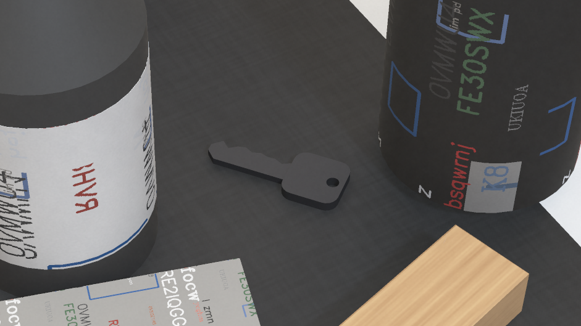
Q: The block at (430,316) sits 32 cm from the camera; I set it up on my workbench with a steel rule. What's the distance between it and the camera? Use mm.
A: The camera is 320 millimeters from the block at (430,316).
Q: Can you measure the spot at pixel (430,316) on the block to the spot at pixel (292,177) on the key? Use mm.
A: 55 millimeters
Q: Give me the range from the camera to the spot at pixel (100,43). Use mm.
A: That's 296 millimeters.
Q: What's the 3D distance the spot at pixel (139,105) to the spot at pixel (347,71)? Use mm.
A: 87 millimeters
